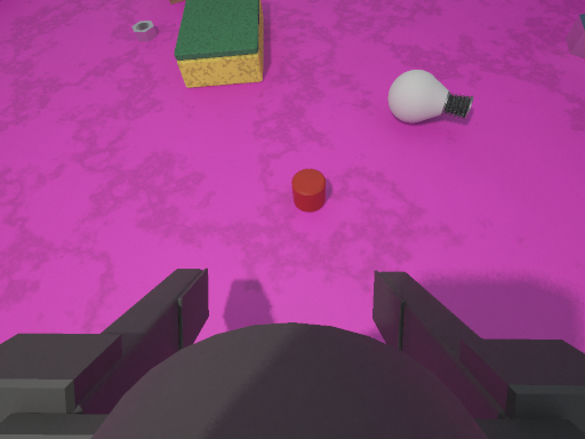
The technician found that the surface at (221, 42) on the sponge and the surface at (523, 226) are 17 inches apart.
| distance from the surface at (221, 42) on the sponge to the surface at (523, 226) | 17 inches |
